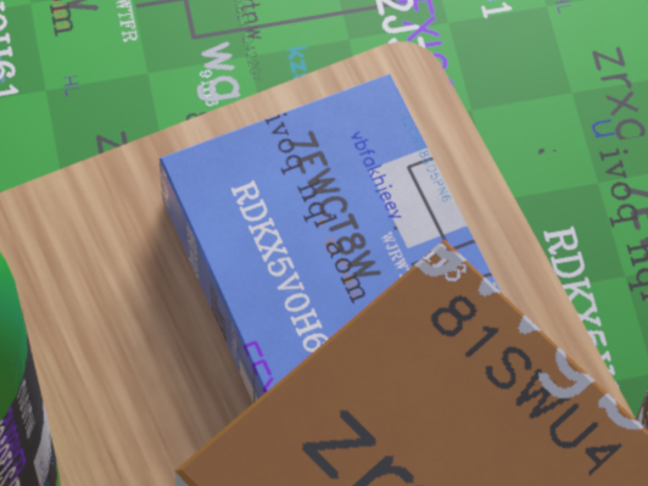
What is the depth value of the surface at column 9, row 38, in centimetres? 70.7 centimetres.
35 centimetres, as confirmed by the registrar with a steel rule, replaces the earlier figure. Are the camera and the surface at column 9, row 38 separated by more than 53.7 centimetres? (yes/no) no
